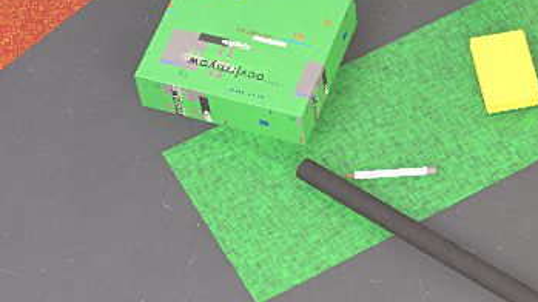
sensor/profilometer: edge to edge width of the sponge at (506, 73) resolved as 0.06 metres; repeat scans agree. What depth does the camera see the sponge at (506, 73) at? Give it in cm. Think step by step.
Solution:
Real size = 6.0 cm (as stated)
Endpoints: (479, 79), (533, 66)
Size in pixels = sqrt((533 - 479)**2 + (79 - 66)**2) = 56 px
Focal length ~ 1870 px
Depth = focal length * real size / size in pixels = 1870 * 6.0 / 56 = 200.4 cm
